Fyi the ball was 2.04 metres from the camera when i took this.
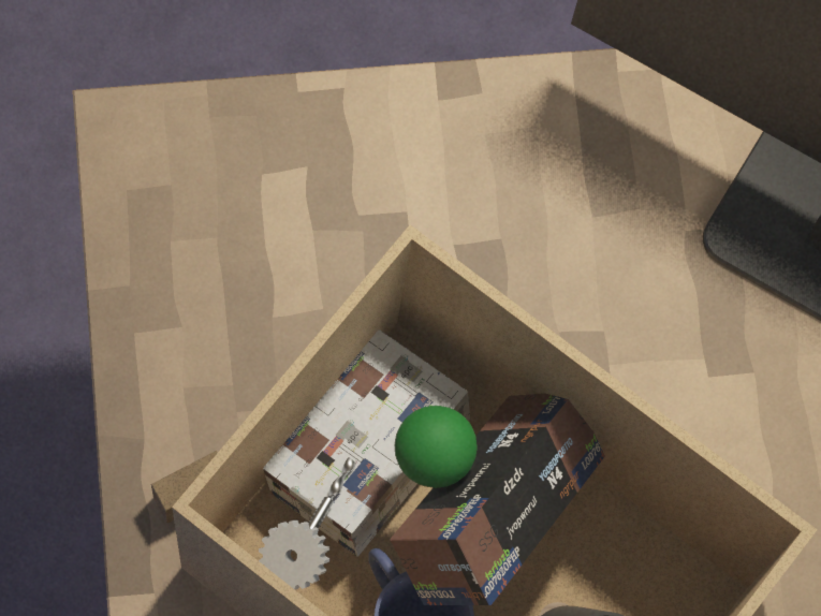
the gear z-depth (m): 2.11
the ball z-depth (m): 2.04
